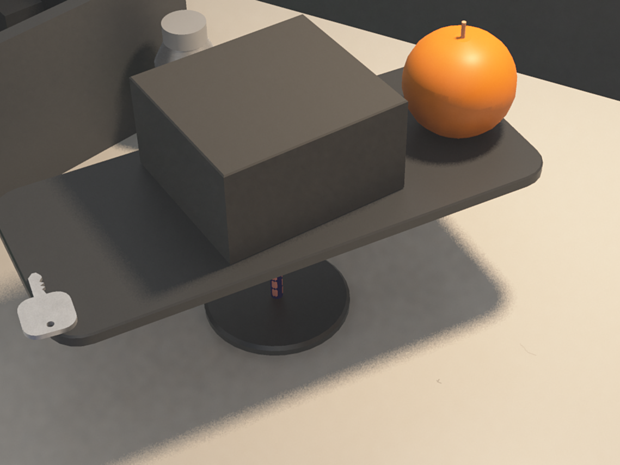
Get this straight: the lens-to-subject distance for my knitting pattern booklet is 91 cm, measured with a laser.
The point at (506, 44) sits 136 cm from the camera.
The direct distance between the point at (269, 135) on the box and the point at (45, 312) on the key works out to 14 cm.
